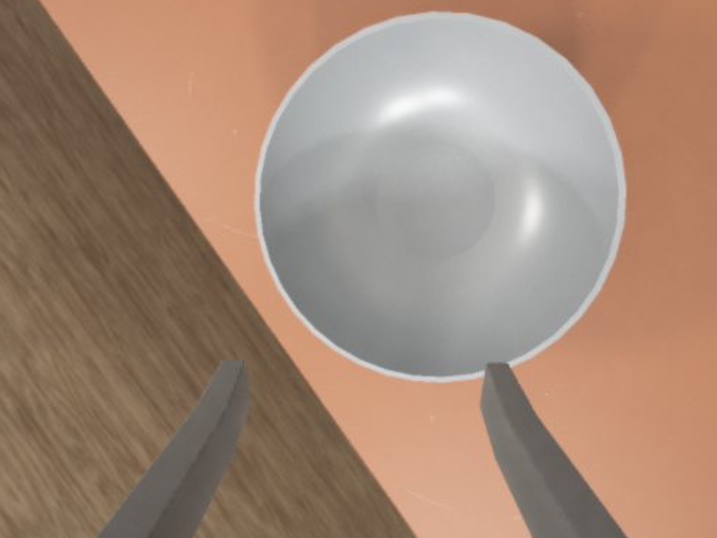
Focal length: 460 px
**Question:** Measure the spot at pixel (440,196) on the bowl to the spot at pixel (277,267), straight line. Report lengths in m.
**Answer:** around 0.111 m

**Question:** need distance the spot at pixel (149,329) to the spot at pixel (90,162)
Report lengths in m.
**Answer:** around 0.329 m

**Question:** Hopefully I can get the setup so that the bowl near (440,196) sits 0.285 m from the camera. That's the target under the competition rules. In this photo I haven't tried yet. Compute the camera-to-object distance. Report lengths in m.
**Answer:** around 0.291 m

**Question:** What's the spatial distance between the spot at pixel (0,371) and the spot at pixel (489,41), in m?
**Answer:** around 0.594 m

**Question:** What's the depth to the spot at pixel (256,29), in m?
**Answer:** around 0.299 m

